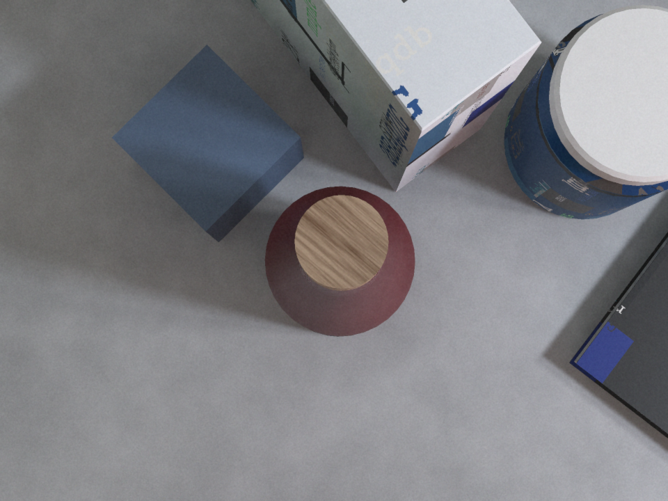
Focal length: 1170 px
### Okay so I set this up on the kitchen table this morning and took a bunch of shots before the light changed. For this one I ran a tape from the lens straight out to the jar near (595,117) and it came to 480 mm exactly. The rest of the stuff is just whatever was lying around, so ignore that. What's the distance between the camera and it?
480 mm

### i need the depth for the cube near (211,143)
Approx. 545 mm

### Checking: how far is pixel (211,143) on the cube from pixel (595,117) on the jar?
Approx. 177 mm

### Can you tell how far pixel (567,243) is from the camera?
Approx. 604 mm

